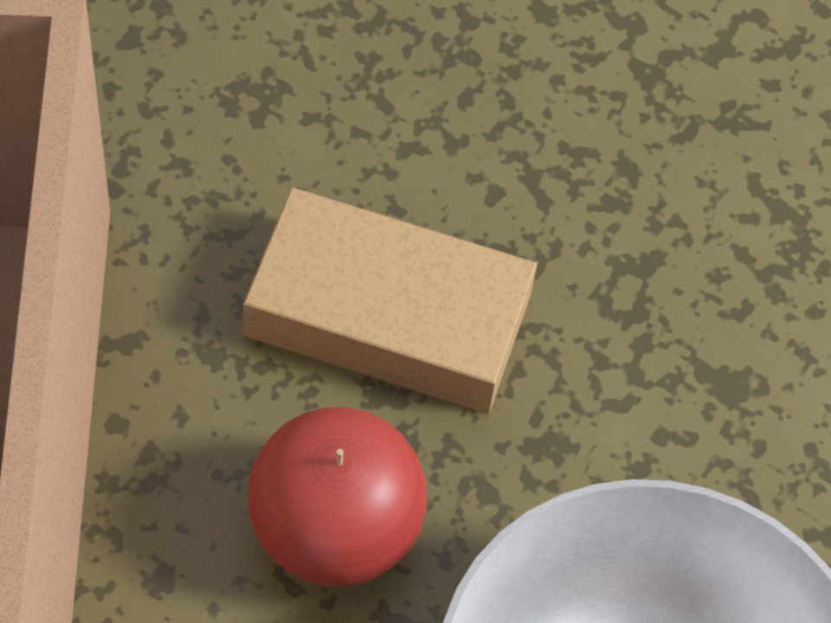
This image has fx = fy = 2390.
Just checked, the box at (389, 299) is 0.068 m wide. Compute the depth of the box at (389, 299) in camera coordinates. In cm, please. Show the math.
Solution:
True span ≈ 6.8 cm (your figure)
Opposite edges: (363, 373), (410, 224)
Apparent span = √((410 - 363)² + (373 - 224)²) = 156 px
Distance = focal length · true span / apparent span = 2390 · 6.8 / 156 = 104.2 cm
